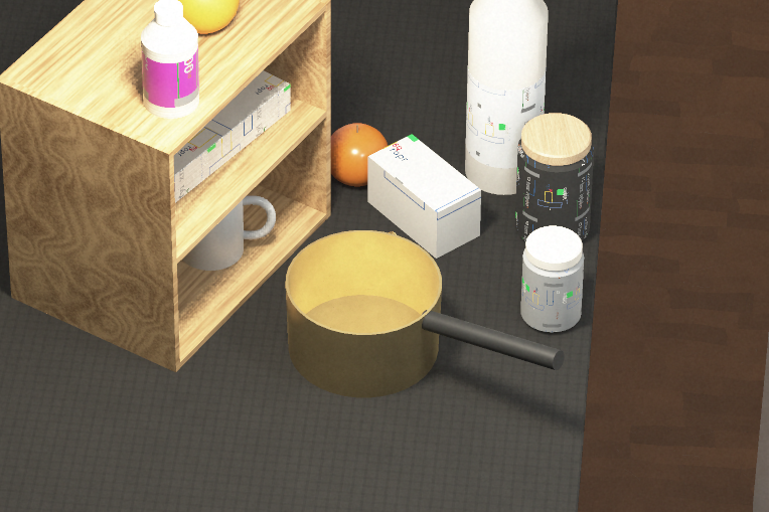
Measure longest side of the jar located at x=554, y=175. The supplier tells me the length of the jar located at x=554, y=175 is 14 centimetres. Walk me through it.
Actual span ≈ 14.0 cm (your figure)
There's nothing to calculate: the length is 14.0 cm.
